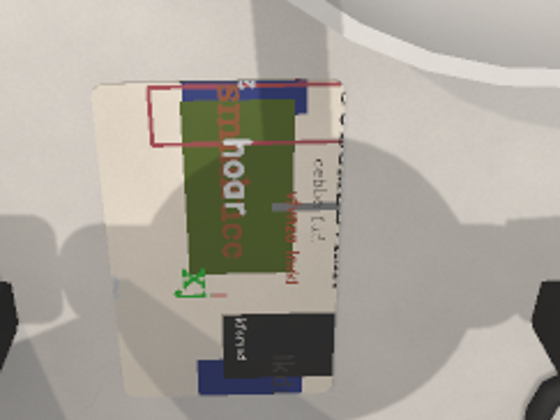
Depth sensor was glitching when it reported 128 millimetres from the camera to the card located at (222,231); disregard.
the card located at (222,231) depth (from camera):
156 millimetres
